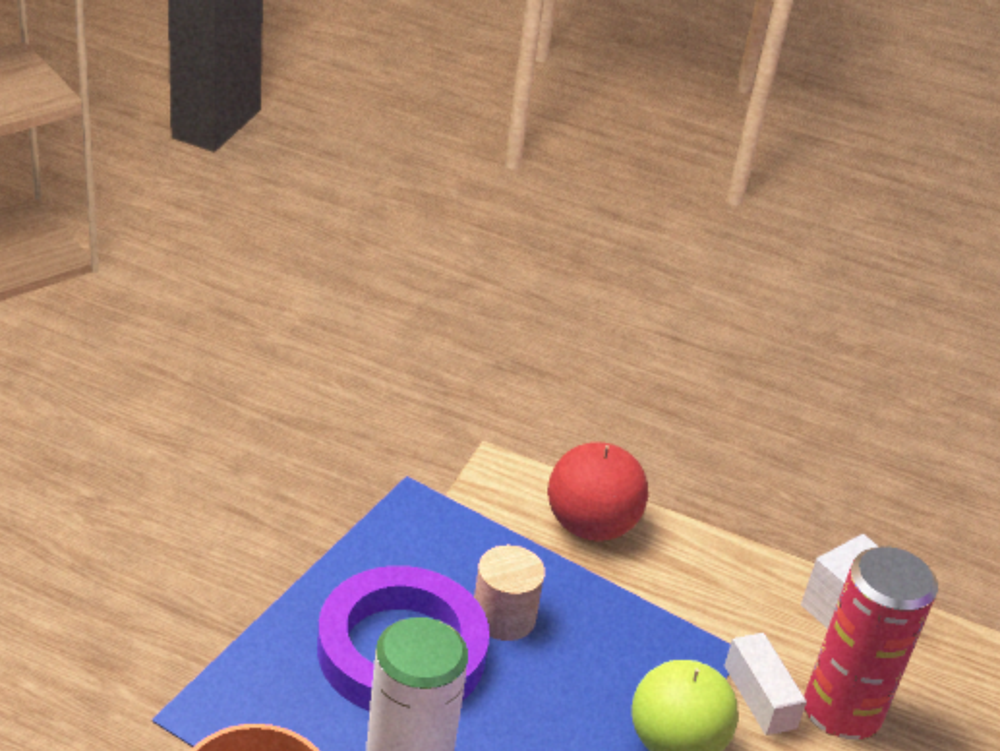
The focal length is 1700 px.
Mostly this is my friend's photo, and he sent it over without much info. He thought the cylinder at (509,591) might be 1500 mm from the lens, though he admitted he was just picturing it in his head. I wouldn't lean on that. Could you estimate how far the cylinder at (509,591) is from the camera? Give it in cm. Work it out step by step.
Real span ≈ 4.1 cm
Opposite edges: (477, 587), (538, 598)
Span in the image = √((538 − 477)² + (598 − 587)²) = 62 px
Depth = focal length × real span ÷ span in the image = 1700 × 4.1 ÷ 62 = 112.4 cm
